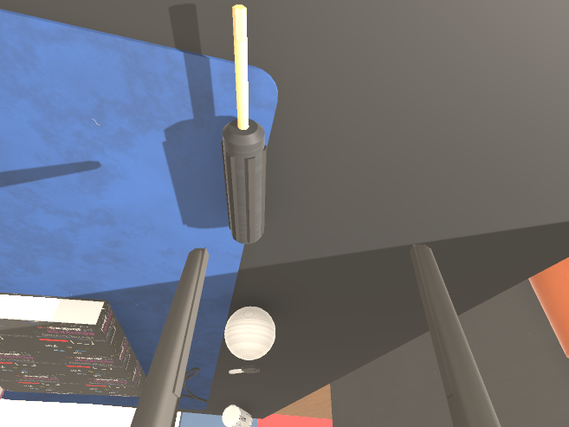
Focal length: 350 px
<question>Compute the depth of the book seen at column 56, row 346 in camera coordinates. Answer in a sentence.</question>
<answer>The range from the camera to the book seen at column 56, row 346 is 32.5 cm.</answer>
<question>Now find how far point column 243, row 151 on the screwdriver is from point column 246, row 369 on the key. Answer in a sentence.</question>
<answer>As the crow flies, point column 246, row 369 on the key to point column 243, row 151 on the screwdriver is 36.5 cm.</answer>
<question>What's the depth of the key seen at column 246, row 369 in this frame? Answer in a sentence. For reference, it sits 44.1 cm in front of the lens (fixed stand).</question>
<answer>The distance between the lens and the key seen at column 246, row 369 is 44.1 cm.</answer>
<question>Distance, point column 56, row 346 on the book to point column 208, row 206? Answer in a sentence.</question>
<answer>A straight line from point column 56, row 346 on the book to point column 208, row 206 would be 23.4 cm long.</answer>
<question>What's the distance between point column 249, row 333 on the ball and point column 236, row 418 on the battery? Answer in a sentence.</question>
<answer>The 3D distance between point column 249, row 333 on the ball and point column 236, row 418 on the battery comes to 39.8 cm.</answer>
